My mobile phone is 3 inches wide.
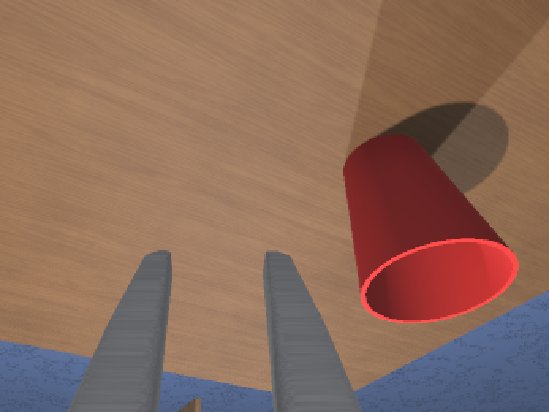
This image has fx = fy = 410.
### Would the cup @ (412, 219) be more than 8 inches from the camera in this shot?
yes

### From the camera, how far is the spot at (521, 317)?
It's about 78 inches away.

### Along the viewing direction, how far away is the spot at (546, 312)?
It's about 77 inches away.

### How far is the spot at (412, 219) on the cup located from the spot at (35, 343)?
Approximately 19 inches.

